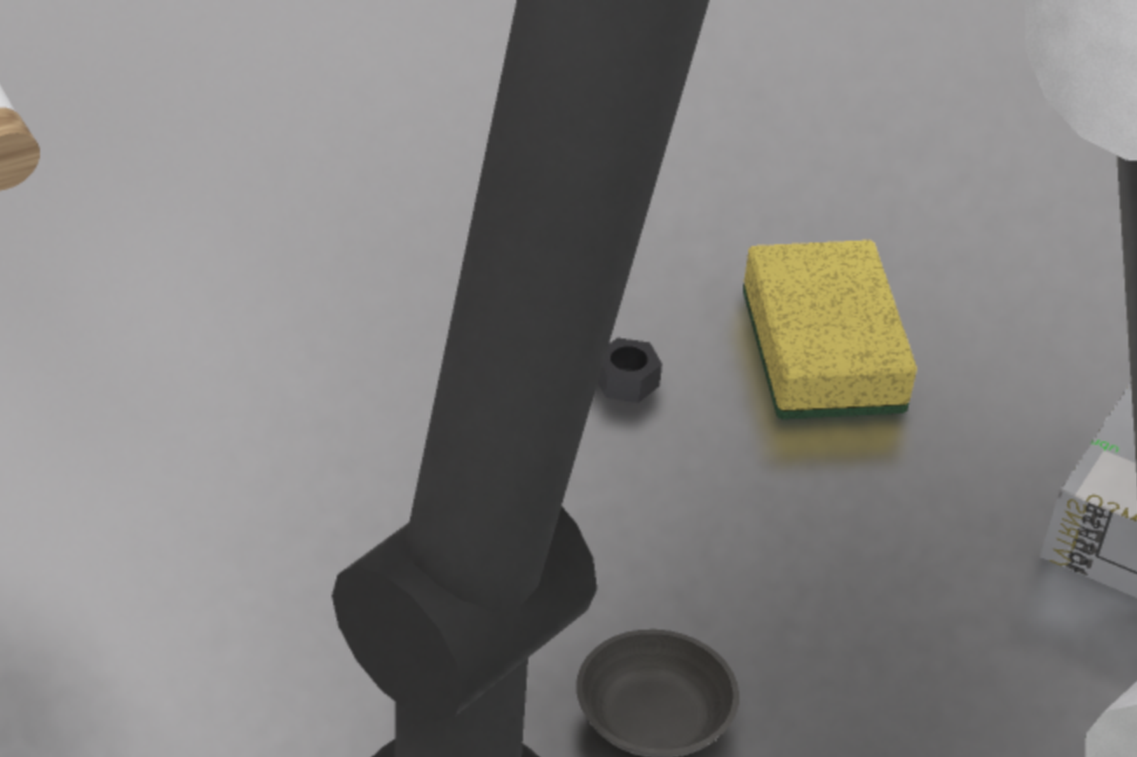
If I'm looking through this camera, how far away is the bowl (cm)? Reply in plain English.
I'd say 111.6cm.

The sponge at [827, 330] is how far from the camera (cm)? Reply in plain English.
Depth: 125cm.

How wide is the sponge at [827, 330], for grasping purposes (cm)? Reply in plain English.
The sponge at [827, 330]: about 8cm.

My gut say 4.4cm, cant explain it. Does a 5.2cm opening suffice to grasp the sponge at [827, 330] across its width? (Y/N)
N

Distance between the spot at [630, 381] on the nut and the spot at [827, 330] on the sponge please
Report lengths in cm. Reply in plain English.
It's about 11.1cm.

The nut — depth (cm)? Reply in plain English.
Maybe 125.2cm.

